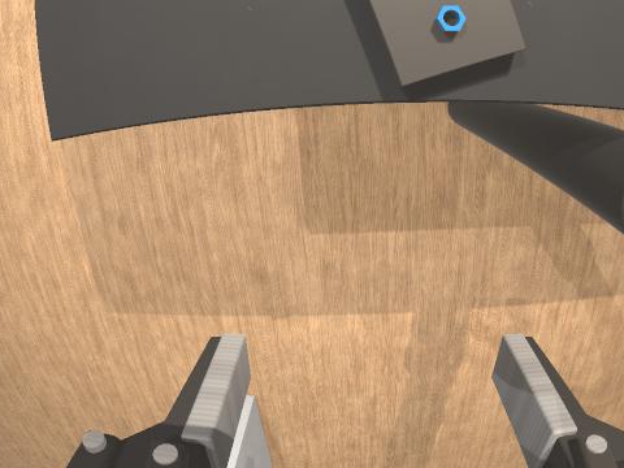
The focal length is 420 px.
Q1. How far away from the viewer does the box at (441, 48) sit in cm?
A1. Depth: 24 centimetres.

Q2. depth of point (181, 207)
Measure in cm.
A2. Maybe 103 centimetres.

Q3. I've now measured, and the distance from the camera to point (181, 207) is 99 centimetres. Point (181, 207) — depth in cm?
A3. The camera is 99 centimetres from point (181, 207).

